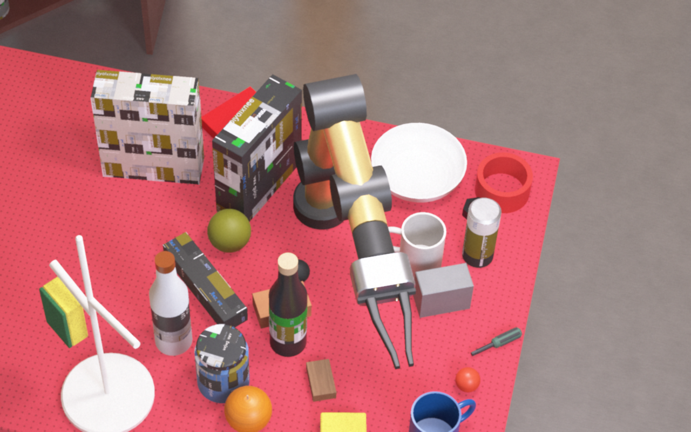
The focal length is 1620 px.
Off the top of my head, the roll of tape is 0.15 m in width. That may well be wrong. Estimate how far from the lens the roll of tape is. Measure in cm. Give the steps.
Actual span ≈ 9.3 cm
Edges: (476, 177), (530, 188)
Span in the image = √((530 - 476)² + (188 - 177)²) = 55 px
Depth = focal length · actual span / span in the image = 1620 · 9.3 / 55 = 273.9 cm
